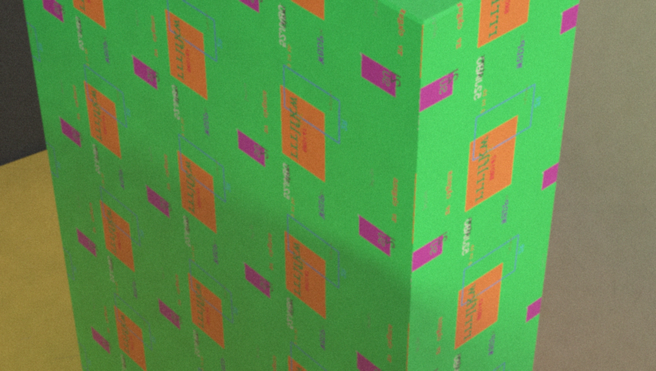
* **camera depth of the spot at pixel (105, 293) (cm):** 53.7
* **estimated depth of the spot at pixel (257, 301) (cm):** 44.4
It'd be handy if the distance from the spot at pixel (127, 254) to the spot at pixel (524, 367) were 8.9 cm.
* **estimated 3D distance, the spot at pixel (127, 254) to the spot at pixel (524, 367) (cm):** 15.1
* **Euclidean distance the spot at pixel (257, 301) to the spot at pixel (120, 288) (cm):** 9.7
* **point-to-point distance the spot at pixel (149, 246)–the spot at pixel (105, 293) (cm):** 5.8
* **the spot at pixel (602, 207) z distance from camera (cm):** 72.9
